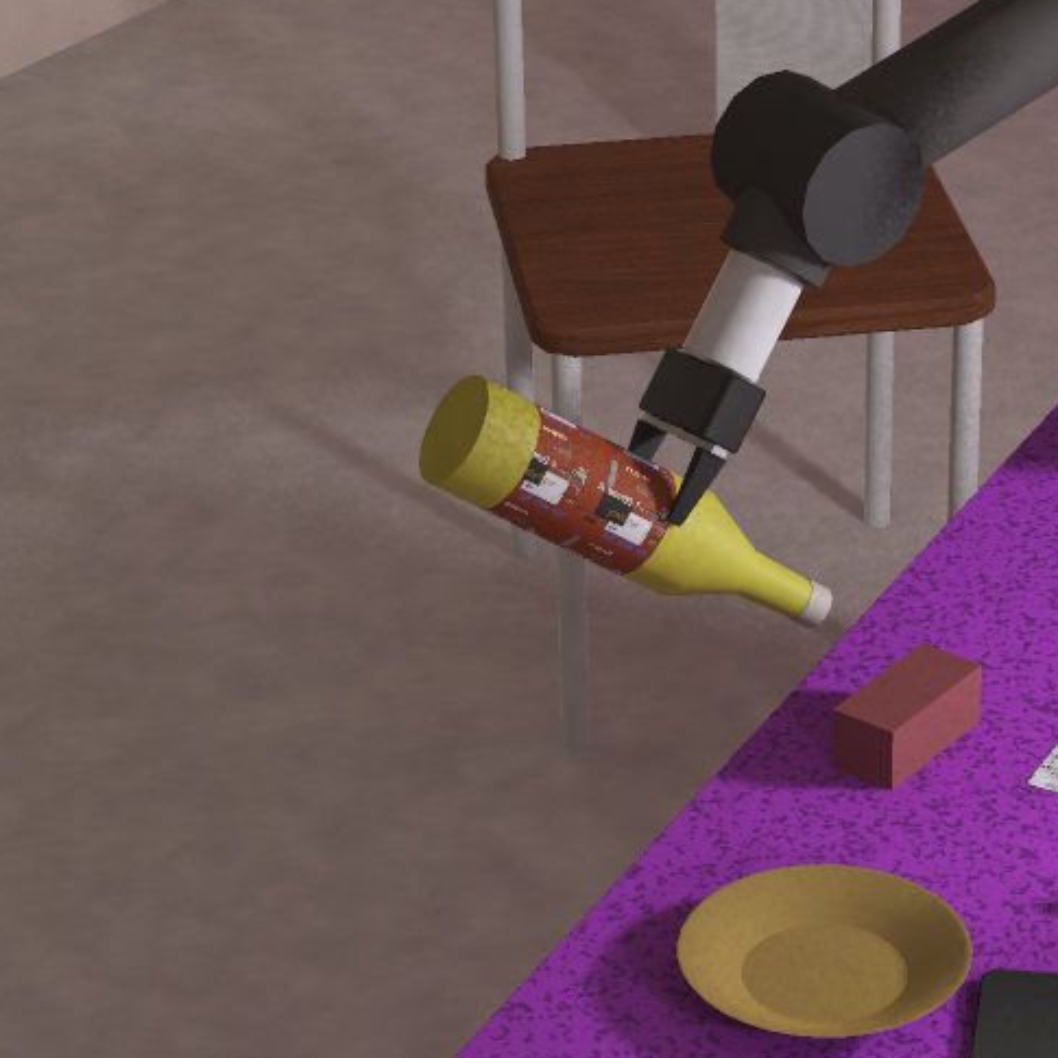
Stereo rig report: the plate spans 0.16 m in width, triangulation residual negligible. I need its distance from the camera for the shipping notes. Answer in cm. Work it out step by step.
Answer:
Actual span ~ 16.0 cm, as given
Opposite edges: (679, 951), (971, 951)
Apparent span = 971 - 679 = 292 px
Focal length ~ 3920 px
Distance from the camera = focal length * actual span / apparent span = 3920 * 16.0 / 292 = 214.8 cm
